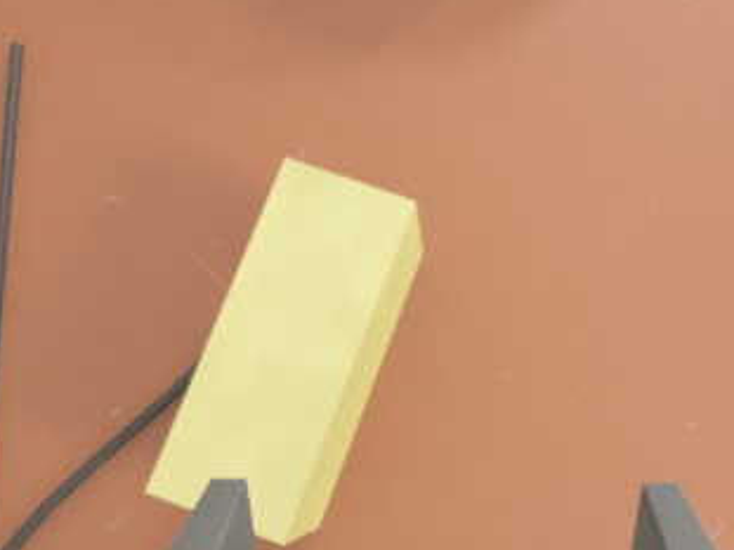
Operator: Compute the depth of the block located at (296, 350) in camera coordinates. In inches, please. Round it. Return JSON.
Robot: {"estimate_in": 10}
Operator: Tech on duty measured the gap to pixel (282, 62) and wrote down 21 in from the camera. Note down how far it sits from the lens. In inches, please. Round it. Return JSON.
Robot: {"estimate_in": 21}
